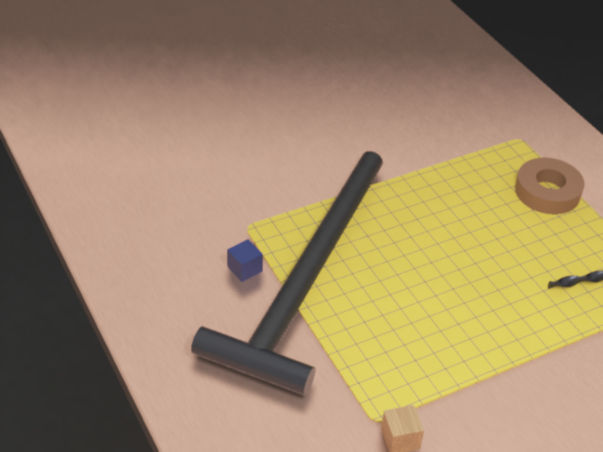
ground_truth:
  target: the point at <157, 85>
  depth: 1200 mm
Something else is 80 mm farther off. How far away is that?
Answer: 1280 mm
